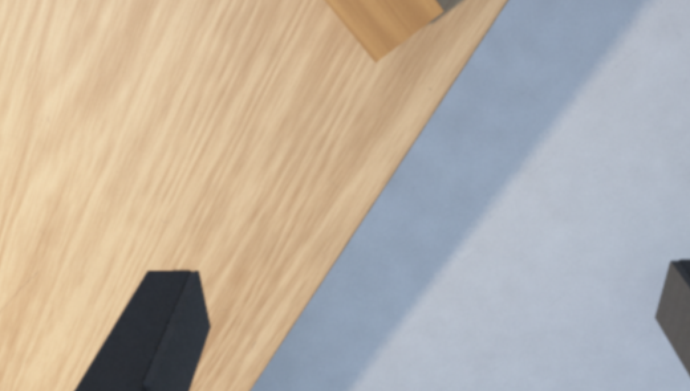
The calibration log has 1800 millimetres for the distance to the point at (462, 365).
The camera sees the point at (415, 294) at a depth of 1660 millimetres.
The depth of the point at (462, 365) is 1800 millimetres.
